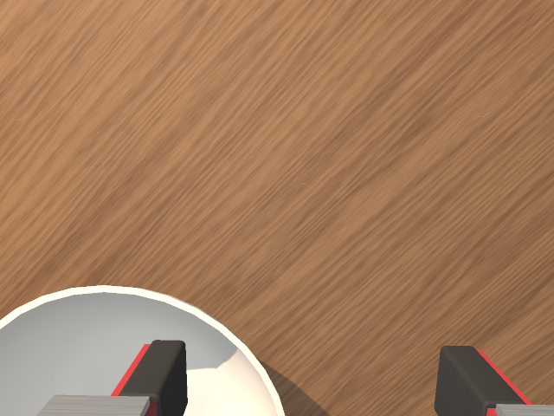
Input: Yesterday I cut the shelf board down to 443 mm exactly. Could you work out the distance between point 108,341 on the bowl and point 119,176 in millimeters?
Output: 87 mm
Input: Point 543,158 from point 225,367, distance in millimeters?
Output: 187 mm
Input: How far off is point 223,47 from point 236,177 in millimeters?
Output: 60 mm
